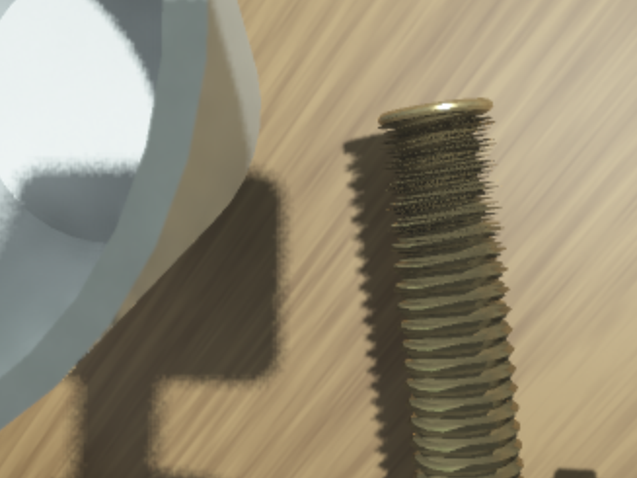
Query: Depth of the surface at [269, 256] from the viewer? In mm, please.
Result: 127
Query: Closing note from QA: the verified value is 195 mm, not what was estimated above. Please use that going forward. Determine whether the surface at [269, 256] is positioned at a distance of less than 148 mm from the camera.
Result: no
